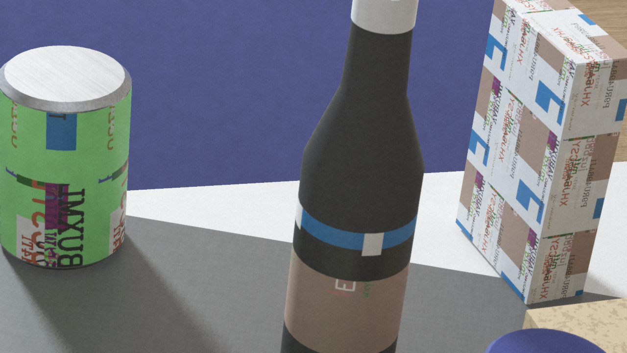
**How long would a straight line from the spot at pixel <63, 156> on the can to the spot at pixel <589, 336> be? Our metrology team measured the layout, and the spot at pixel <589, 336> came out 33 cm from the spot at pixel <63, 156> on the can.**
33 cm

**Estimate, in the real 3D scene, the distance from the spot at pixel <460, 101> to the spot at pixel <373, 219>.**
73.9 cm

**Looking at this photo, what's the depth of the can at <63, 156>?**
95.7 cm

